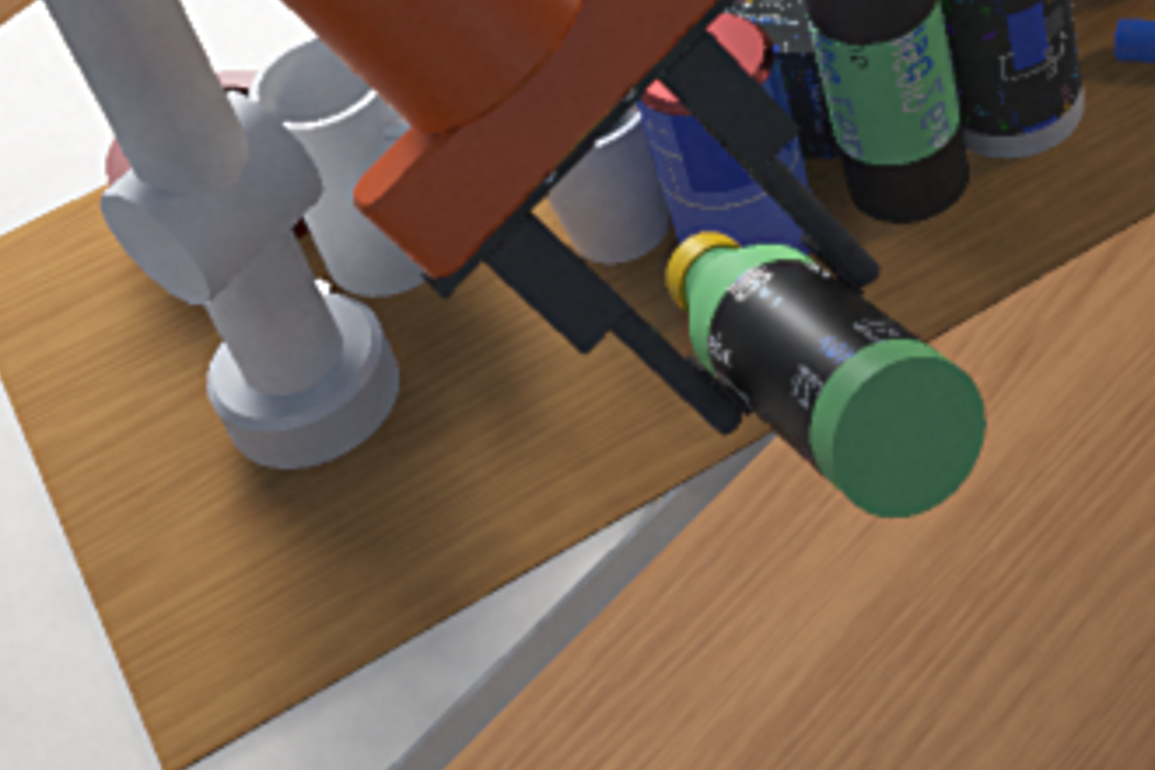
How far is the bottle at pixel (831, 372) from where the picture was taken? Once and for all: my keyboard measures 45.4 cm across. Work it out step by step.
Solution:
Actual size ≈ 4.9 cm
Opposite edges: (766, 426), (873, 306)
Size in pixels = √((873 - 766)² + (426 - 306)²) = 161 px
Focal length ≈ 2270 px
Depth = focal length · actual size / size in pixels = 2270 · 4.9 / 161 = 69.1 cm
